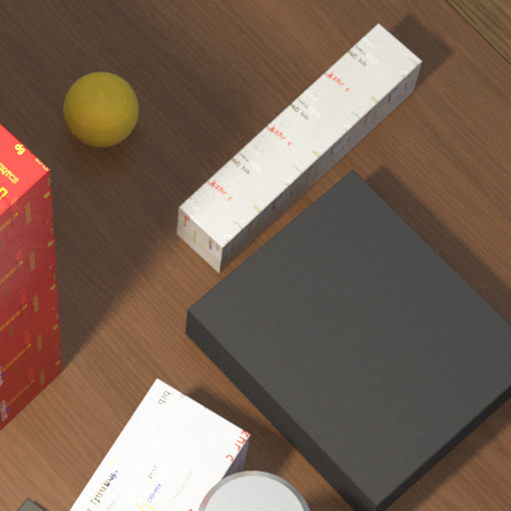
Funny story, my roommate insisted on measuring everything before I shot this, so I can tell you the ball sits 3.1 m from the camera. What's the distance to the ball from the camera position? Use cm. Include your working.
Depth ≈ 310.0 cm (given)
There's nothing to calculate: the depth is 310.0 cm.
